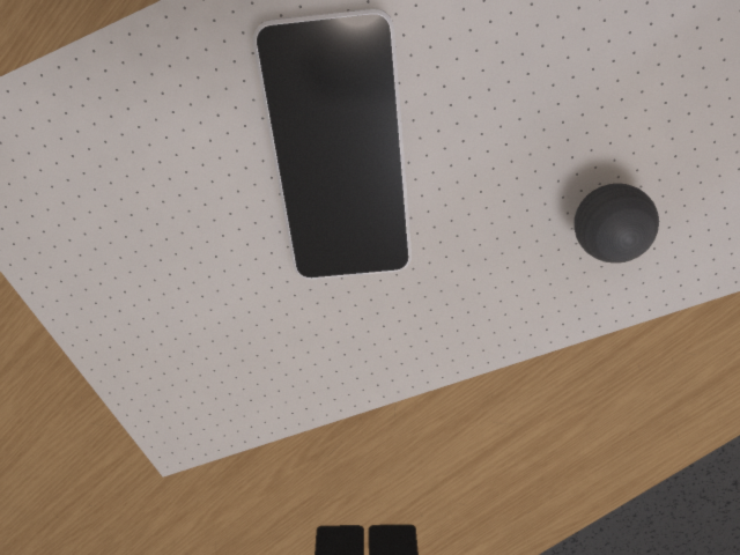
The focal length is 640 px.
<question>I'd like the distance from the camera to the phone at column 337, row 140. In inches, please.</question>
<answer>13.2 inches</answer>
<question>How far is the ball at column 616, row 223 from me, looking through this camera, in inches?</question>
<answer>12.8 inches</answer>
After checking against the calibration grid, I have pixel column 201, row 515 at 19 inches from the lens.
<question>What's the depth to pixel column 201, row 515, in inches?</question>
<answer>19 inches</answer>
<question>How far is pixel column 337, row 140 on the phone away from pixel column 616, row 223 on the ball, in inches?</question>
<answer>5.9 inches</answer>
